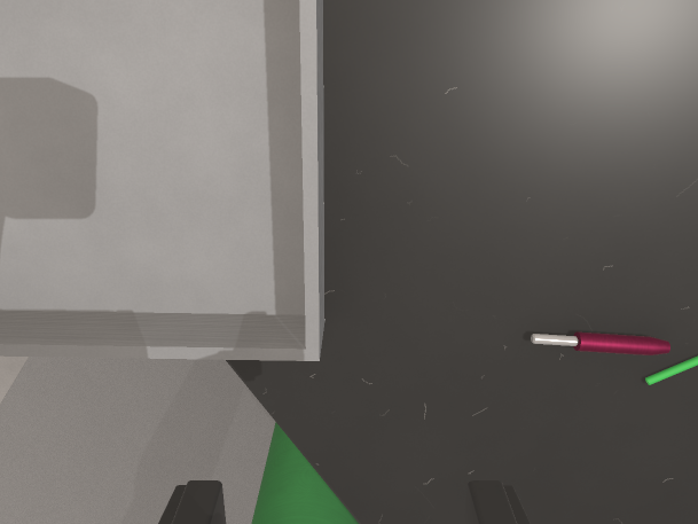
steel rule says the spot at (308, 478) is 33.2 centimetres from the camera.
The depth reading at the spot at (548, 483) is 18.5 centimetres.
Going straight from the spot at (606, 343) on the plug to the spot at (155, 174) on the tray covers 14.1 centimetres.
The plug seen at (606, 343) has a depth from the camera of 16.1 centimetres.
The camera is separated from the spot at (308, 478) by 33.2 centimetres.
